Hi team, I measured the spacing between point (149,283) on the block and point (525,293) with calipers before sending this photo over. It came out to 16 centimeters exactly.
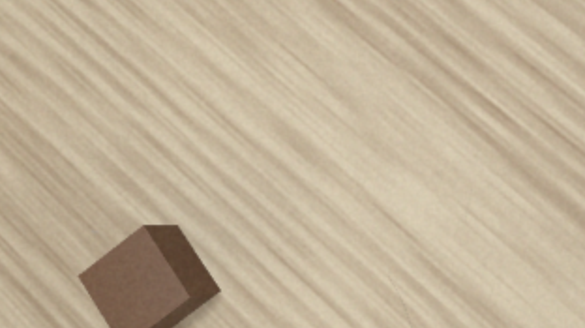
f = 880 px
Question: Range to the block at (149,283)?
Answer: 37.9 centimeters

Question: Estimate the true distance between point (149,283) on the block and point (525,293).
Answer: 16 centimeters

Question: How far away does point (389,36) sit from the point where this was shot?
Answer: 39.6 centimeters

